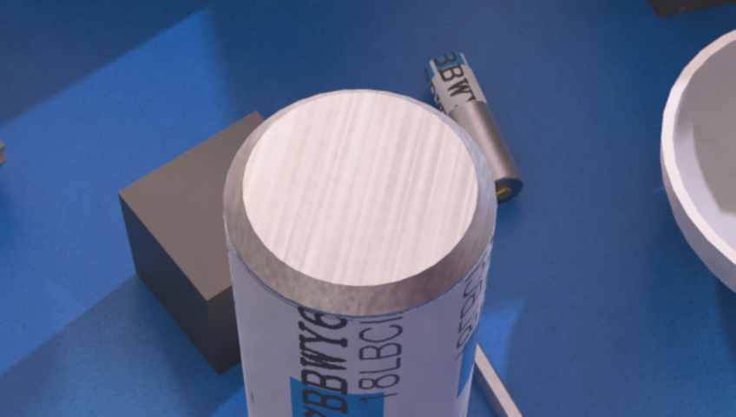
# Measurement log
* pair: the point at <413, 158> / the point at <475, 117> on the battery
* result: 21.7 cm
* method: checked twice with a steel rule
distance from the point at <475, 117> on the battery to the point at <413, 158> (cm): 21.7
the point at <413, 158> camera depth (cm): 38.9
